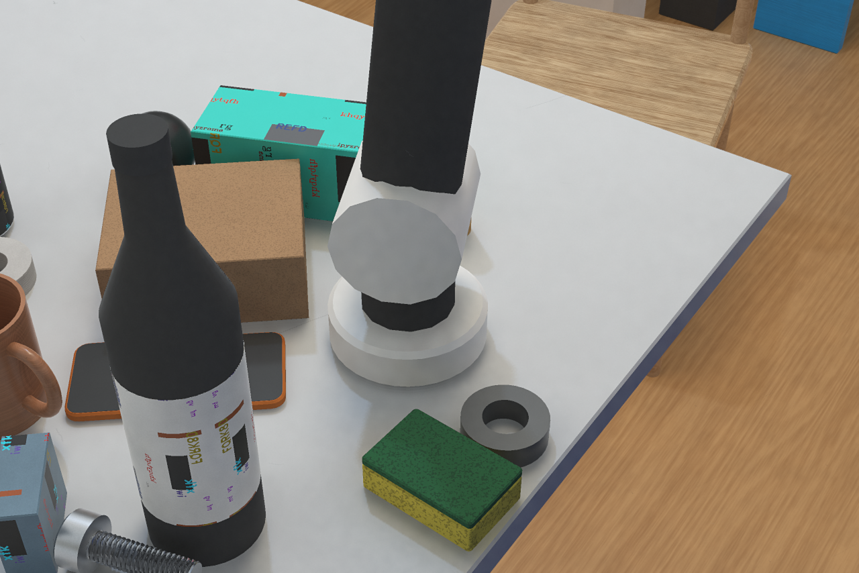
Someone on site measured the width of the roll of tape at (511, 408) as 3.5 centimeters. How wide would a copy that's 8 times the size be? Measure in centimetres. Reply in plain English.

That comes to 28 centimeters.

